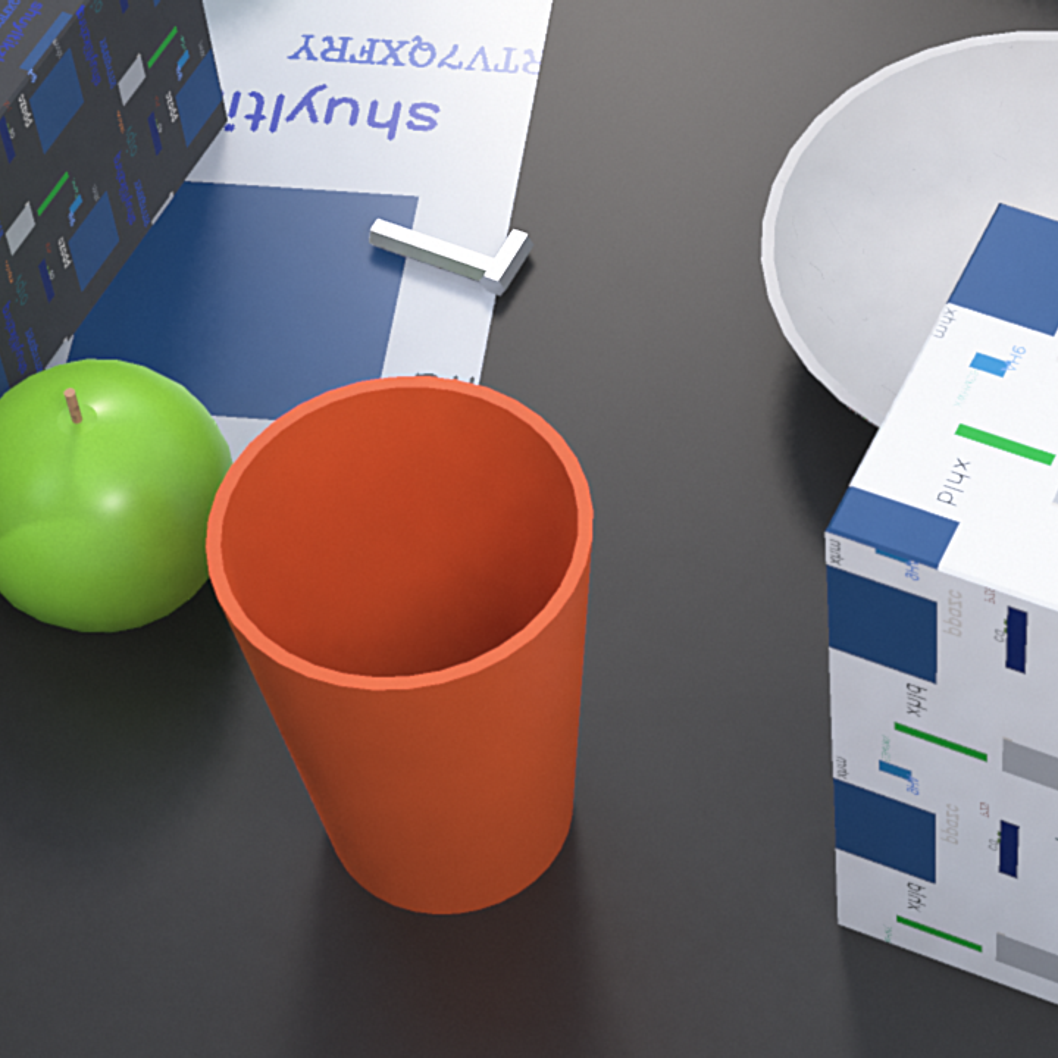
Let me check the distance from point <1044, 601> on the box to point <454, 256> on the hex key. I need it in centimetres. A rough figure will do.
29 cm
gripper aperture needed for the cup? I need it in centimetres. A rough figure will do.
8 cm
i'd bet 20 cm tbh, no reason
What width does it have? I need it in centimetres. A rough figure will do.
8 cm
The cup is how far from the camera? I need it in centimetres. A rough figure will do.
90 cm
